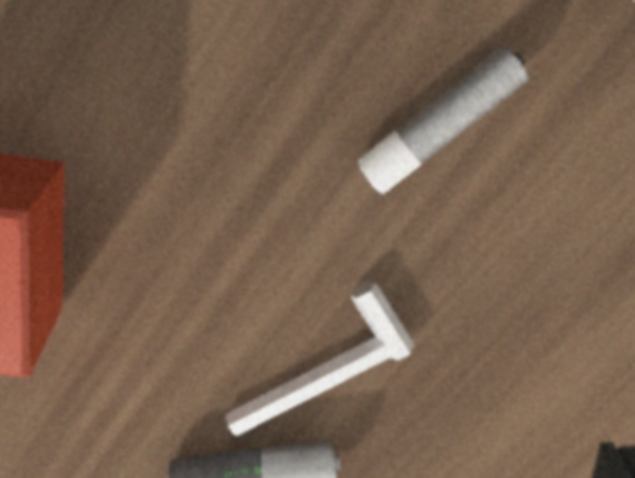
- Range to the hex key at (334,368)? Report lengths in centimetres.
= 22.2
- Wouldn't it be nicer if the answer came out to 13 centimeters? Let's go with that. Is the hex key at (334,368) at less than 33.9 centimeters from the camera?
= Yes.
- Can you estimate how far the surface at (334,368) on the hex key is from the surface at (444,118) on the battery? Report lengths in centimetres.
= 7.7
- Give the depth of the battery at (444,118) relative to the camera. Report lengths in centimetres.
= 19
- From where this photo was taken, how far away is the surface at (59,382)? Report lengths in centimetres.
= 22.6
